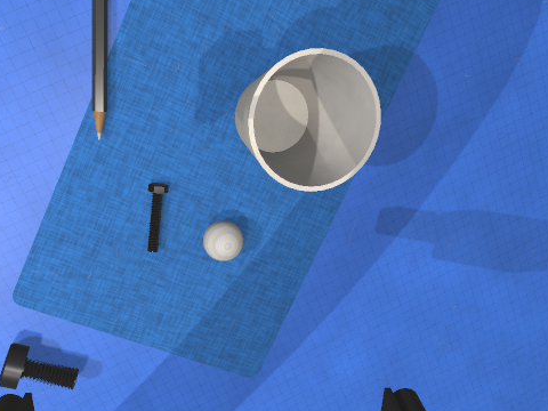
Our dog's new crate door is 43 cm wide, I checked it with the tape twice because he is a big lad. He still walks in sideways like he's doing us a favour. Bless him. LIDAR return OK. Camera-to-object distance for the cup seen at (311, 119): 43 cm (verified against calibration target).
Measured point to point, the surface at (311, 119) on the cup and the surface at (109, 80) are 16 cm apart.
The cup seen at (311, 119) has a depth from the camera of 43 cm.
